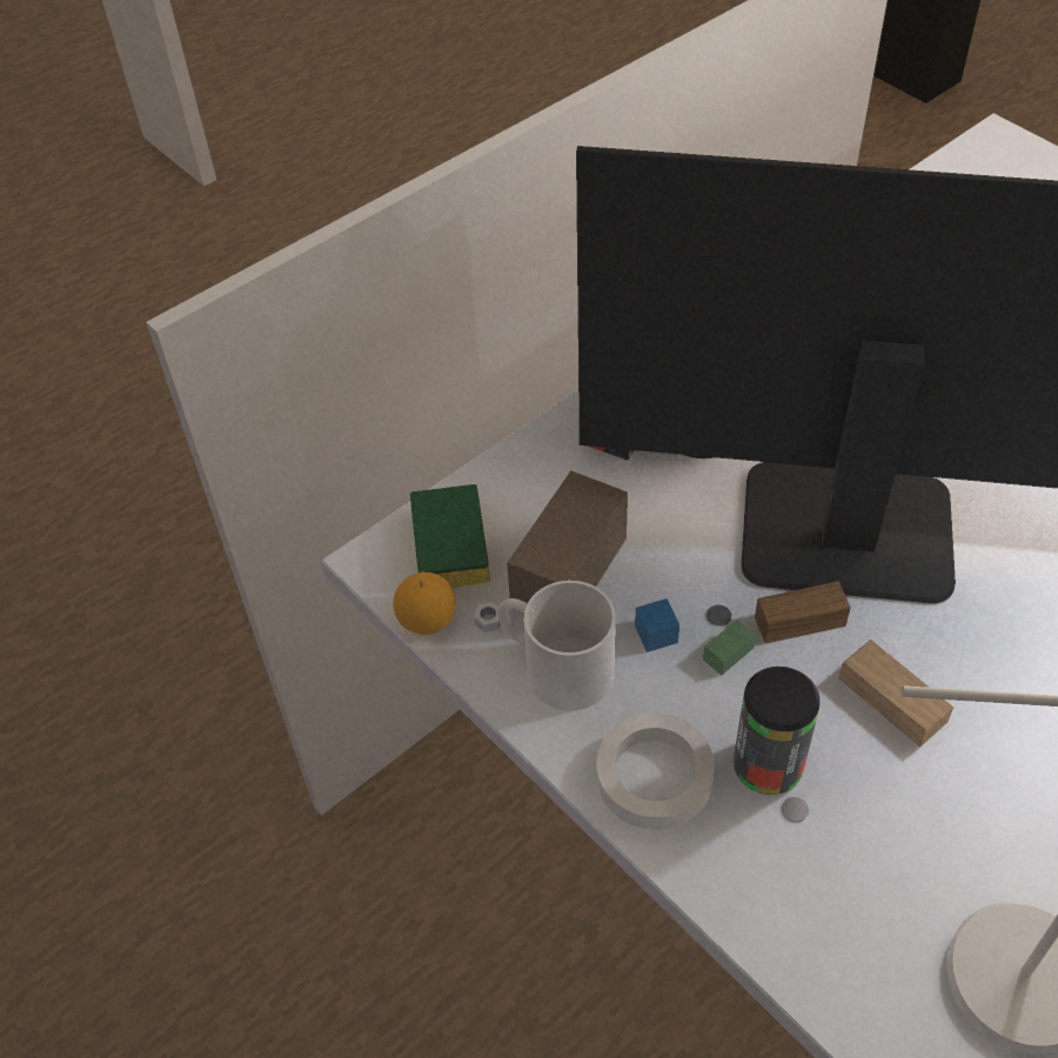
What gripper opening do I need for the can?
2.5 in.
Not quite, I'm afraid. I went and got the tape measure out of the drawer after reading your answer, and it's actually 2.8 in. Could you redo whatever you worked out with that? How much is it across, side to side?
2.8 in.
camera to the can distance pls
50.2 in.
